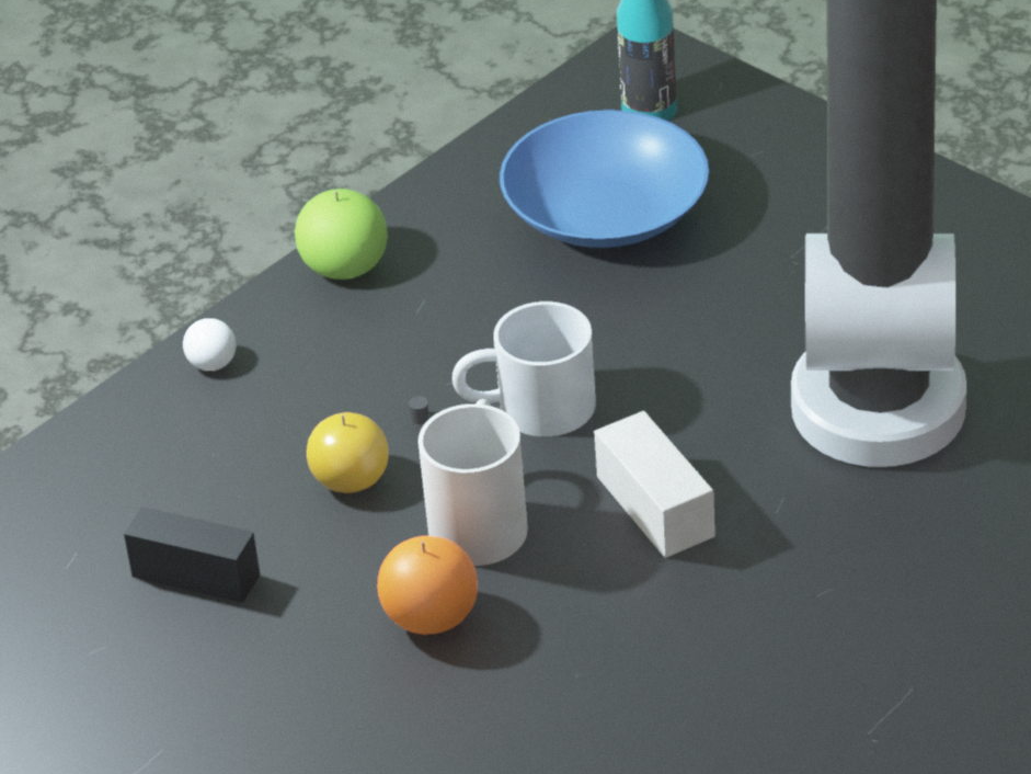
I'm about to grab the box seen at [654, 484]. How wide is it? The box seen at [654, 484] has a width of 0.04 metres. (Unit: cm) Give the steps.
Actual size ~ 4.0 cm (as stated)
Answer: 4.0 cm
